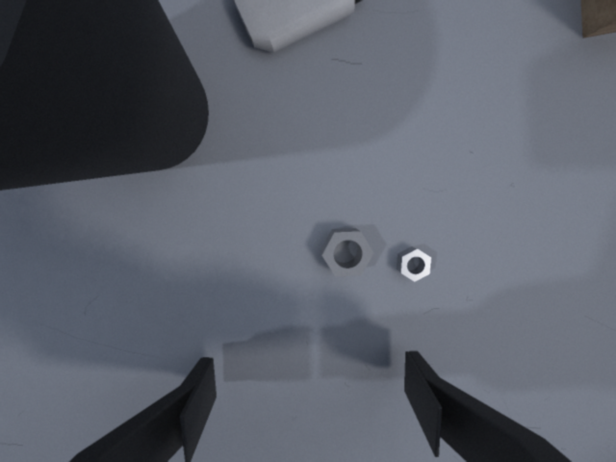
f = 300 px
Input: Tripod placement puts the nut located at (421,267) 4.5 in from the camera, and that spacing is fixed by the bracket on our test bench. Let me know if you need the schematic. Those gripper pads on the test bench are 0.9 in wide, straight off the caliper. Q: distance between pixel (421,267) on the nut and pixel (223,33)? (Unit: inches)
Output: about 4.3 in
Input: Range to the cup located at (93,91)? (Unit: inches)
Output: about 1.6 in
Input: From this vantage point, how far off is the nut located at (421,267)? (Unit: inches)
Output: 4.5 in
